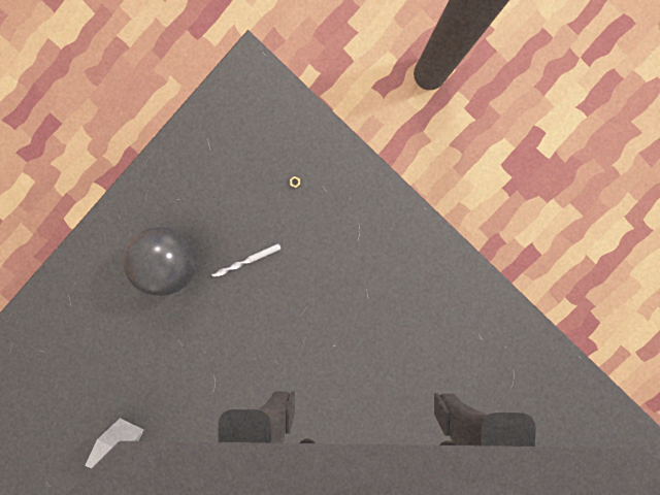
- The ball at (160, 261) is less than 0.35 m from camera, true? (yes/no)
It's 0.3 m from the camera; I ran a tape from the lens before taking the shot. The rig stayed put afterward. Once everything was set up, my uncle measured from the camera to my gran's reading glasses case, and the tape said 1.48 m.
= yes
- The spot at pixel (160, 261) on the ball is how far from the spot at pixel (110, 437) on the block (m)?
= 0.16
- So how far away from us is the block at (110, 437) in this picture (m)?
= 0.34
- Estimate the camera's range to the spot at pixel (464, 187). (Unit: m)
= 0.93
